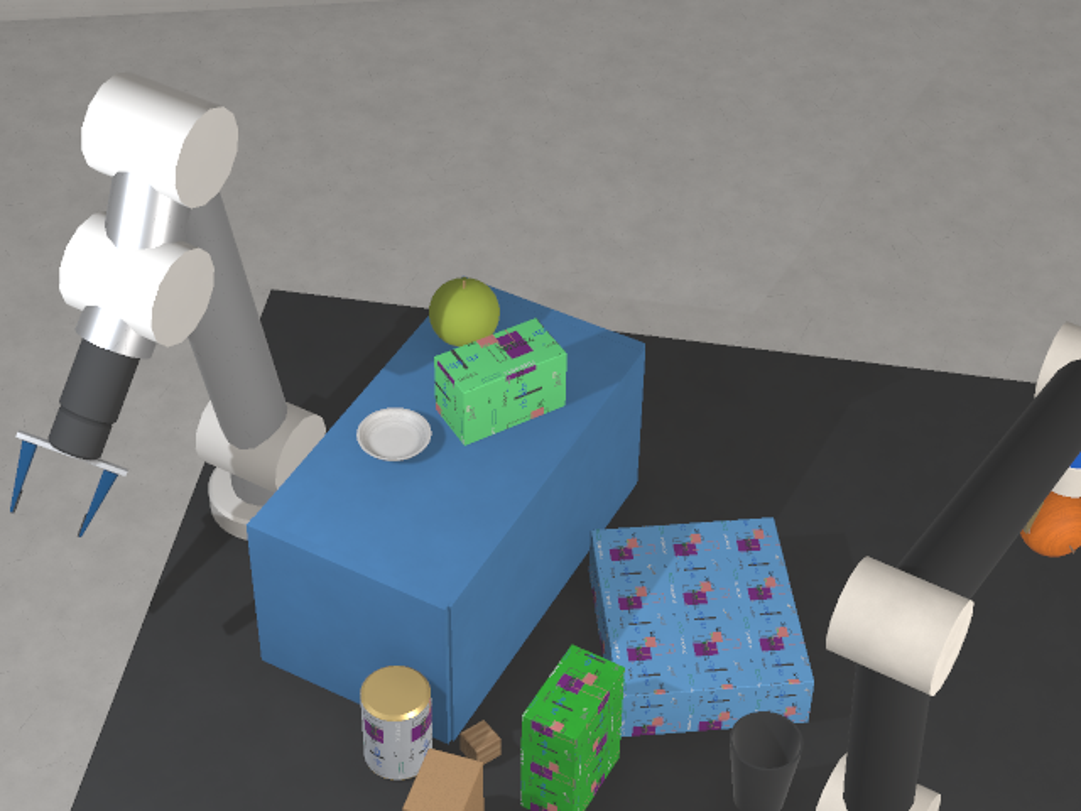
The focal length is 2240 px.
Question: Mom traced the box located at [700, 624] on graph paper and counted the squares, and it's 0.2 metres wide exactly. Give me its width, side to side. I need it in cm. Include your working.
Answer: Actual span: about 20.0 cm (from the question)
Answer: 20.0 cm
